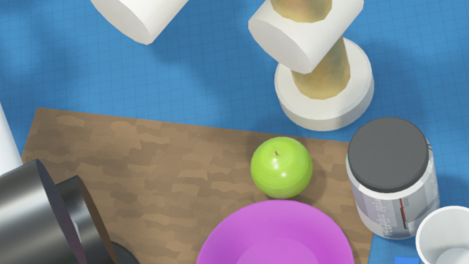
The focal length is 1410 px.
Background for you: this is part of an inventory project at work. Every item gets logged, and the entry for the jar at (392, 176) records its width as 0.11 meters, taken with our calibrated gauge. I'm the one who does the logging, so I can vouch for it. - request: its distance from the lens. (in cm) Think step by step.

Real size ≈ 11.0 cm (from the question)
Edge pixels: (352, 188), (434, 167)
Apparent size = sqrt((434 - 352)^2 + (188 - 167)^2) = 85 px
Depth = focal length * real size / apparent size = 1410 * 11.0 / 85 = 182.5 cm
